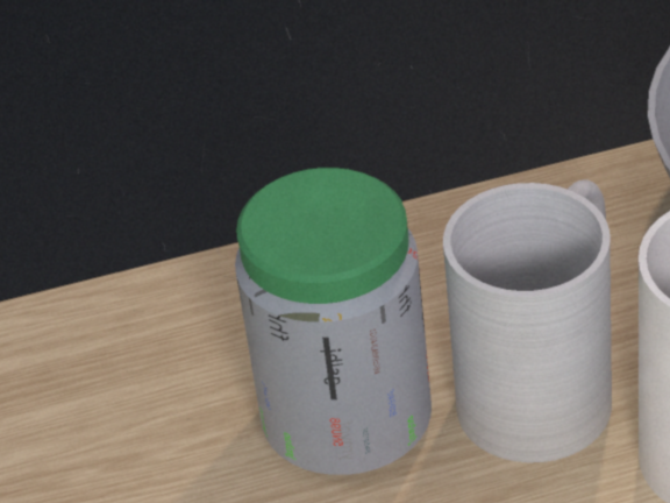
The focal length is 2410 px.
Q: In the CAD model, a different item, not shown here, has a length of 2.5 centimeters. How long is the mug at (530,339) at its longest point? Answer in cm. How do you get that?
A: Distance from the camera: about 98.9 cm
Edge pixels: (524, 183), (535, 461)
Size in pixels = sqrt((535 - 524)^2 + (461 - 183)^2) = 278 px
Actual size = distance from the camera * size in pixels / focal length = 98.9 * 278 / 2410 = 11.4 cm
